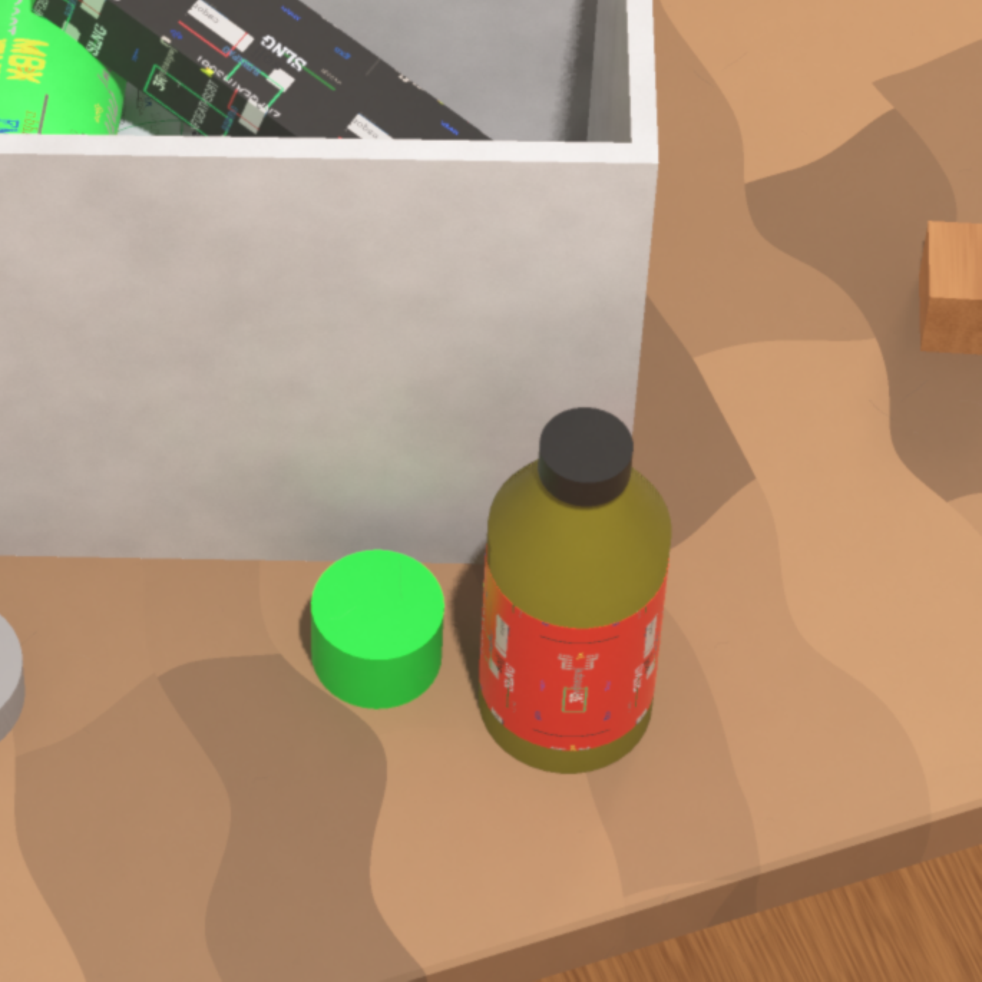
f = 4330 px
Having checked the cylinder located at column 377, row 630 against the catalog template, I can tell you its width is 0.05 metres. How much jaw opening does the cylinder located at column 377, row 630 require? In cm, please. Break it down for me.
Actual size = 5.0 cm (as stated)
No estimate is needed, so the answer is 5.0 cm.
